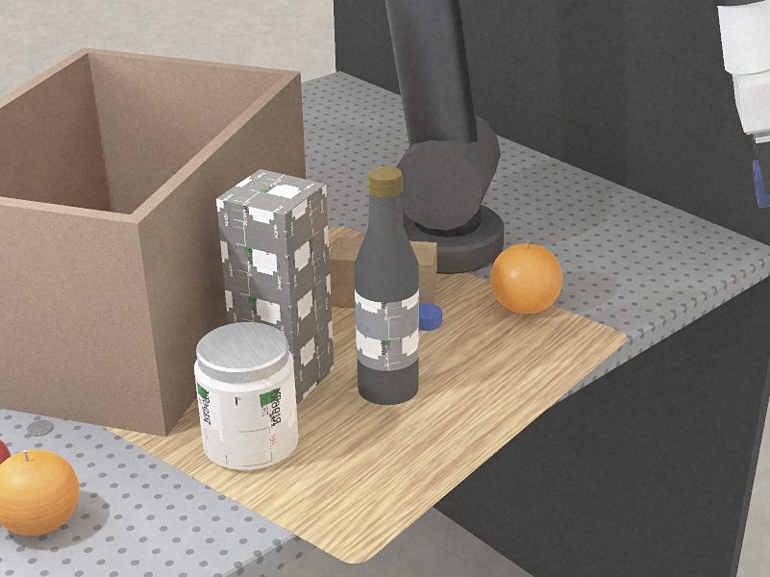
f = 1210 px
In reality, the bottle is 58 millimeters wide.
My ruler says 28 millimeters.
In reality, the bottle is 28 millimeters wide.
